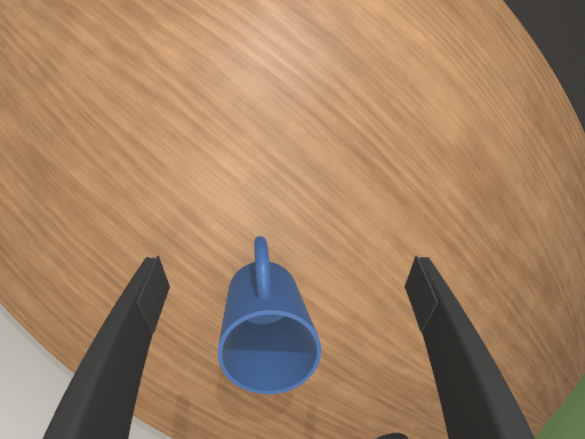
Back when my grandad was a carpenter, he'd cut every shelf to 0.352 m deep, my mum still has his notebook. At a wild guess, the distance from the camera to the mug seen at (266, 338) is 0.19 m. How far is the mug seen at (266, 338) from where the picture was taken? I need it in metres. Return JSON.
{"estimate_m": 0.27}
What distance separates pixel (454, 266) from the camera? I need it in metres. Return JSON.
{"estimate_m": 0.327}
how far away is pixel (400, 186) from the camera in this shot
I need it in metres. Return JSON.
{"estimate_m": 0.302}
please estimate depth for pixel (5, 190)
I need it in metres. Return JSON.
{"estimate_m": 0.24}
